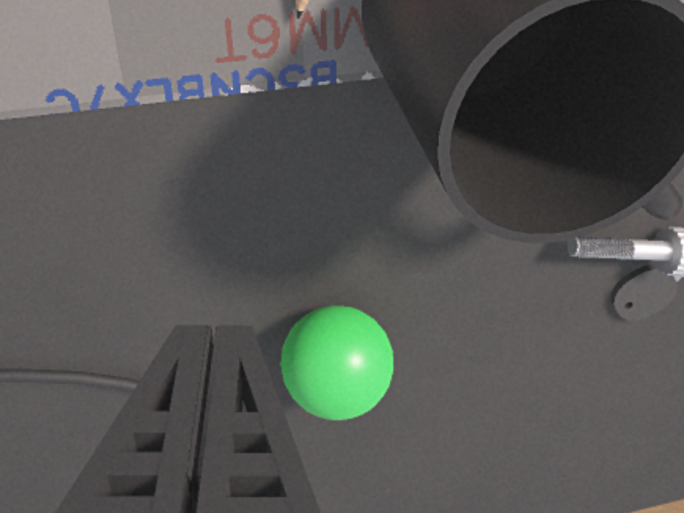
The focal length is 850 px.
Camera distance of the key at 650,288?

36.5cm

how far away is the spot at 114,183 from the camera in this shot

28.1cm

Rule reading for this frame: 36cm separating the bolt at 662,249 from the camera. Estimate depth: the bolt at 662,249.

36cm

